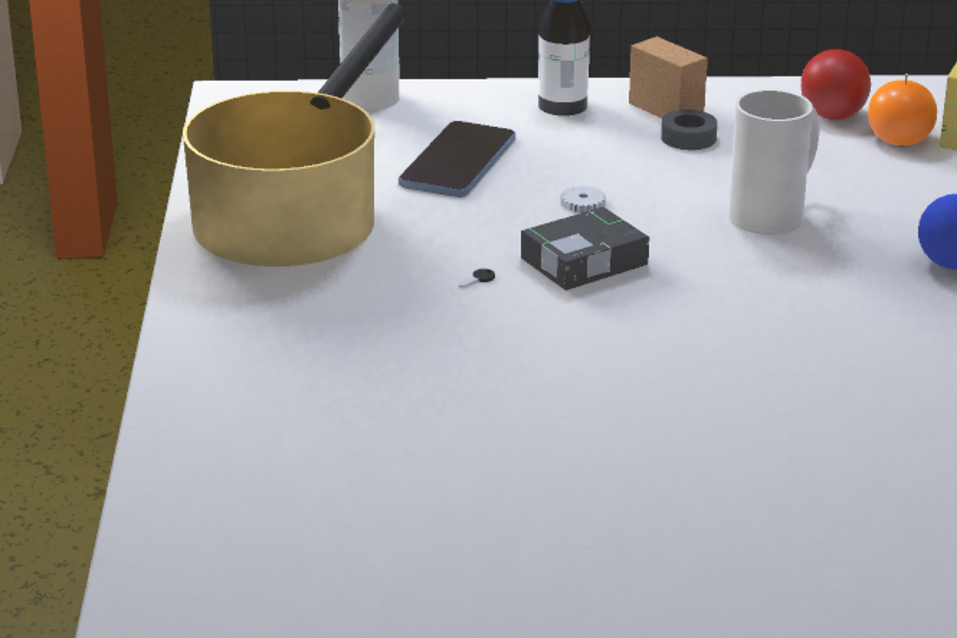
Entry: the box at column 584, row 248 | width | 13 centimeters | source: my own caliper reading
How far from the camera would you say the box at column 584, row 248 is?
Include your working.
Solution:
Physical size ≈ 13.0 cm (as stated)
Edge pixels: (530, 264), (639, 231)
Size in the image = √((639 − 530)² + (264 − 231)²) = 114 px
Focal length ≈ 2110 px
Distance from the camera = focal length × physical size / size in the image = 2110 × 13.0 / 114 = 240.6 cm
